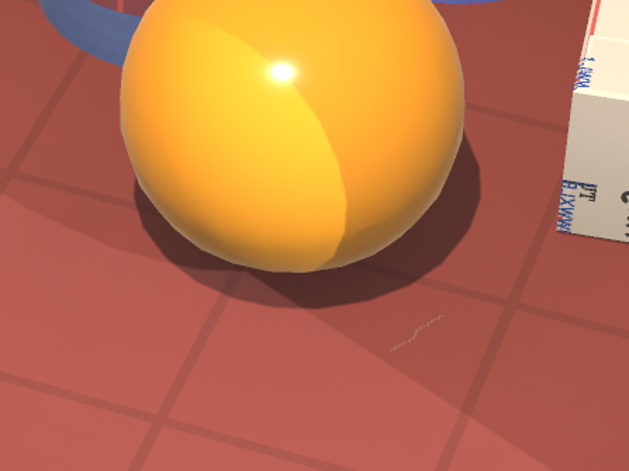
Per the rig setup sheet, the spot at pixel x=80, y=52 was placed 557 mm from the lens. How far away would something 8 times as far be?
4456 mm
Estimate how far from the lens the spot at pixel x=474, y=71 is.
557 mm
